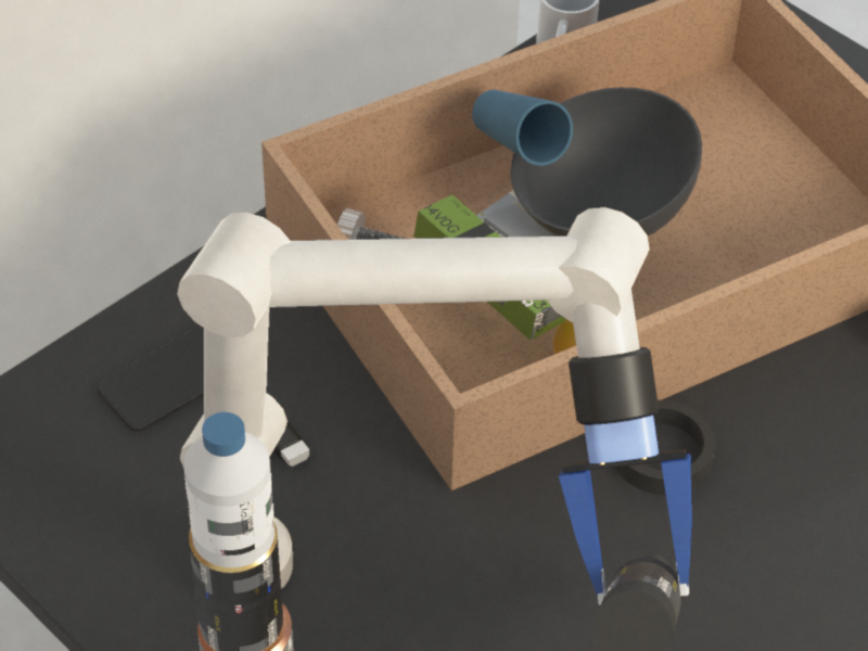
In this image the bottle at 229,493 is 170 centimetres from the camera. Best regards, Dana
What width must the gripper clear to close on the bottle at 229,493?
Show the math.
Distance ≈ 170.0 cm (given)
Opposite edges: (187, 494), (270, 485)
Span in the image = √((270 - 187)² + (494 - 485)²) = 83 px
Focal length ≈ 2050 px
Physical span = distance × span in the image / focal length = 170.0 × 83 / 2050 = 6.9 cm
